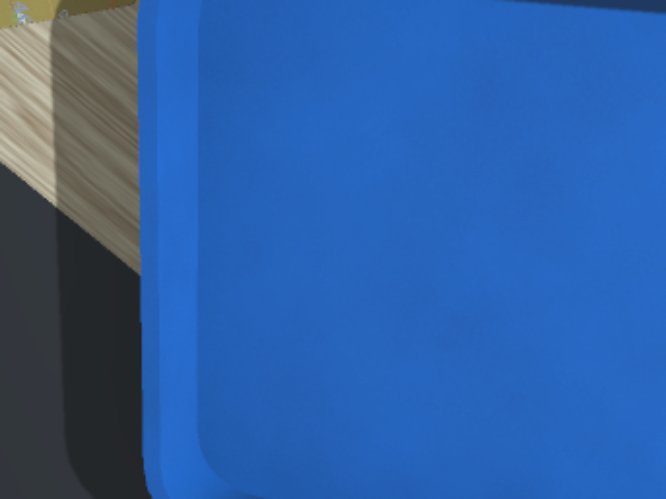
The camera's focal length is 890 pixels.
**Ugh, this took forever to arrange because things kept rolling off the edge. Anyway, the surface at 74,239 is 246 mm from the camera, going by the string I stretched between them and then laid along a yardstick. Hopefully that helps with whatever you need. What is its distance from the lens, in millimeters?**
246

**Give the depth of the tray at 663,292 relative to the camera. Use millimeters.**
200

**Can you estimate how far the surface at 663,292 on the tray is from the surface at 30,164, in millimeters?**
163

